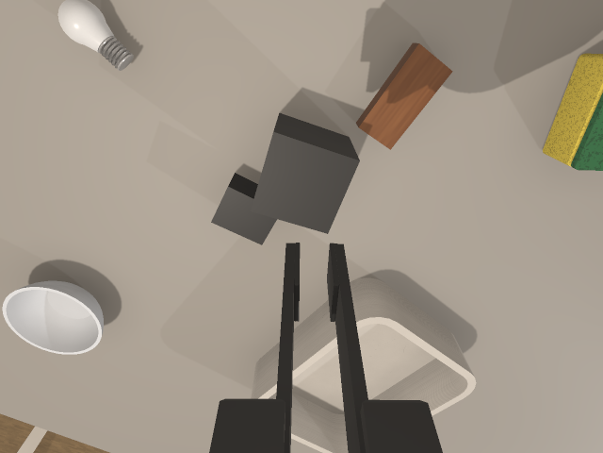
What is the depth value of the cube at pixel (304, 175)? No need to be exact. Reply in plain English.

20 cm or so.

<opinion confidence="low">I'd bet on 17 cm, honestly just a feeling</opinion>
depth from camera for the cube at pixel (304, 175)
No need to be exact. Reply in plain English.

20 cm from the camera.

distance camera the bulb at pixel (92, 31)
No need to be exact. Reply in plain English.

The bulb at pixel (92, 31) sits about 19 cm away.

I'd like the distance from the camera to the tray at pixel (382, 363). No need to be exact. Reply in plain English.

That's 36 cm.

